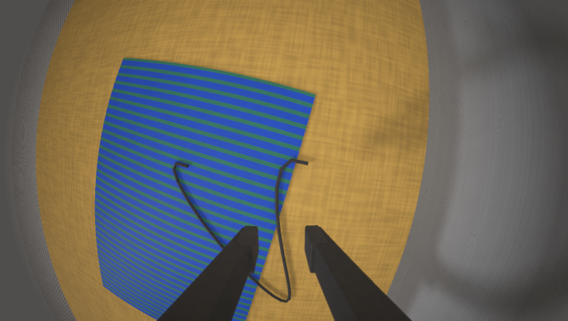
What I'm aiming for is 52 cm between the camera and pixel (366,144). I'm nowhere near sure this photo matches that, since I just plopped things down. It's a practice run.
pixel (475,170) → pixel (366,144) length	41.9 cm
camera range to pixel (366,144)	21.2 cm
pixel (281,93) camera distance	20.7 cm
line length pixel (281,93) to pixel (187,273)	25.1 cm
